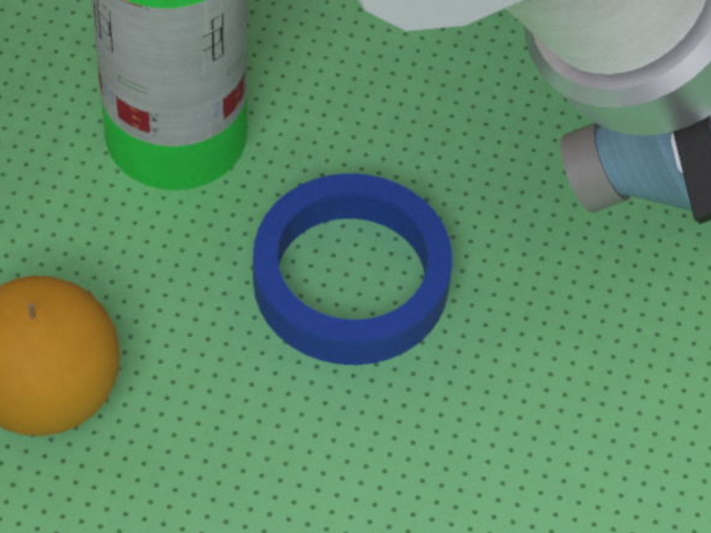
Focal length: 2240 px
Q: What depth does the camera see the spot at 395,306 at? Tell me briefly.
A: It's about 114cm away.
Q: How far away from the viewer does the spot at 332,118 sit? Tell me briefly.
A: About 120.2cm from the camera.
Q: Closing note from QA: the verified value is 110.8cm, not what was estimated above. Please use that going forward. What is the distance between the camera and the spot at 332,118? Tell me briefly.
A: 110.8cm from the camera.
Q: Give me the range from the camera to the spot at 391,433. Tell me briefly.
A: 101.4cm from the camera.
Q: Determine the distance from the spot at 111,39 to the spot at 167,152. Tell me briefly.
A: Straight line: 7.6cm.
